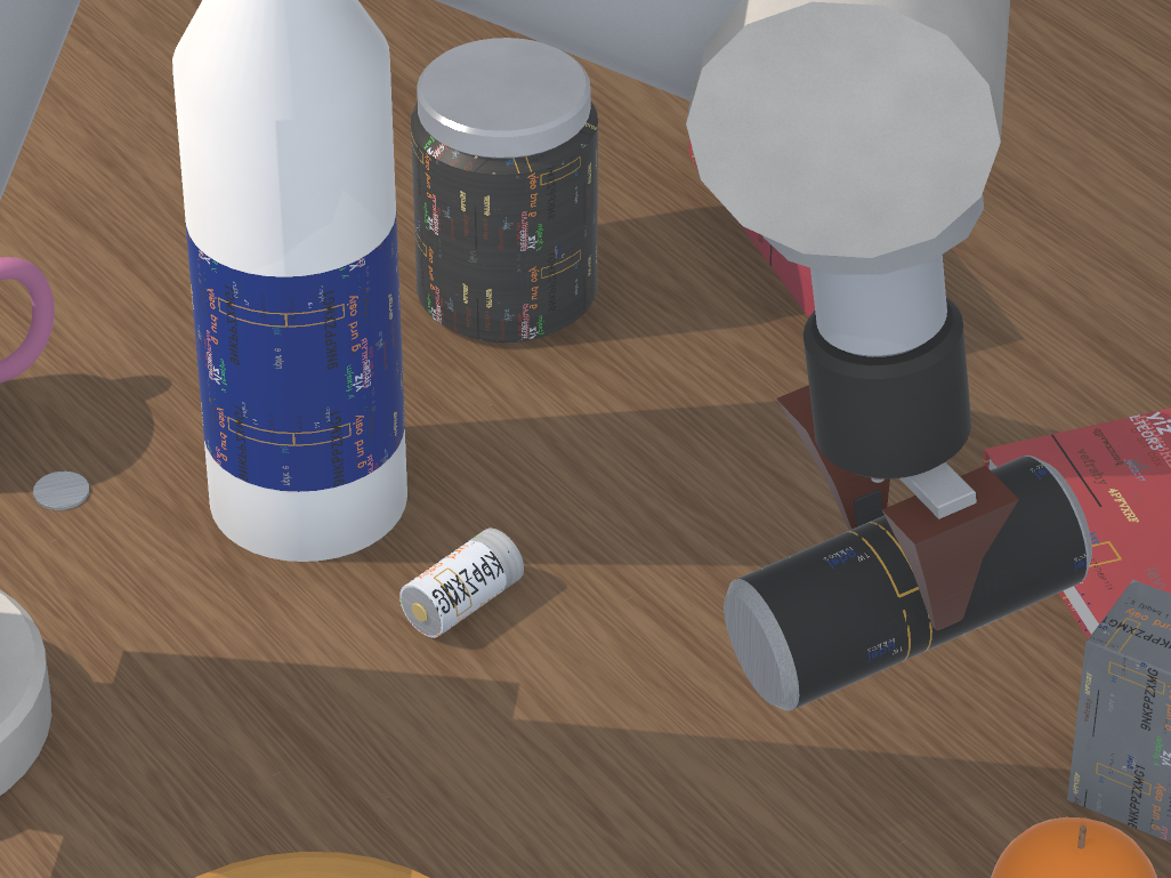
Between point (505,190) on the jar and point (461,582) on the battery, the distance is 0.7 ft.
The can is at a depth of 4.5 ft.
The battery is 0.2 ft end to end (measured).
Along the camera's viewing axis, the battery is 5.6 ft out.
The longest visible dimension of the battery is 0.2 ft.
